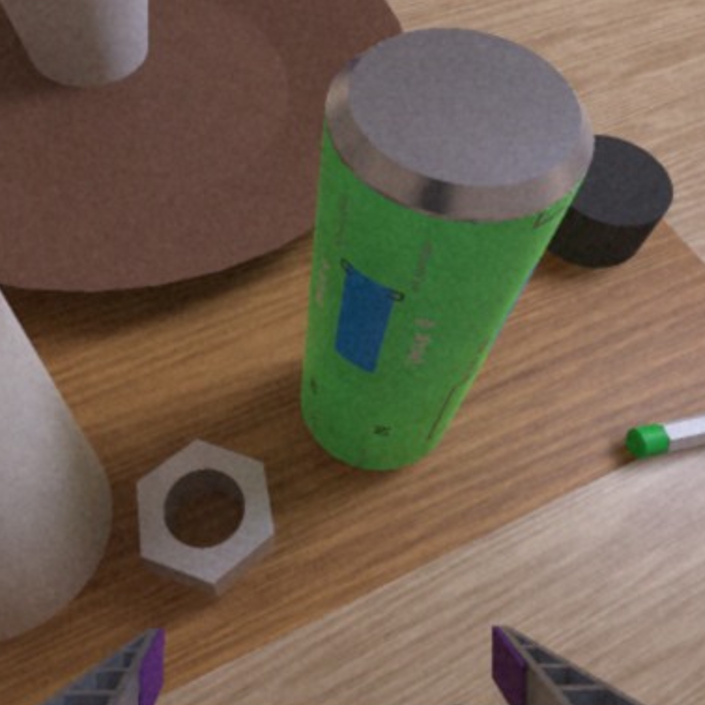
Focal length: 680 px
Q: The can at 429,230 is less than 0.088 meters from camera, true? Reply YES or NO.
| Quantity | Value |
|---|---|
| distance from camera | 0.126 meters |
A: NO
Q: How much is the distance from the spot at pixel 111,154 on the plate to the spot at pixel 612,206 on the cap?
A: 0.21 meters
